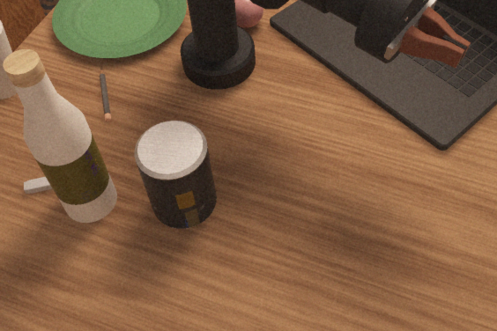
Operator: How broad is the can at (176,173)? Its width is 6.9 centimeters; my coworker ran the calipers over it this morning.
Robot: 6.9 centimeters.
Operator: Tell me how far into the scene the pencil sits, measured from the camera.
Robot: 77.9 centimeters.
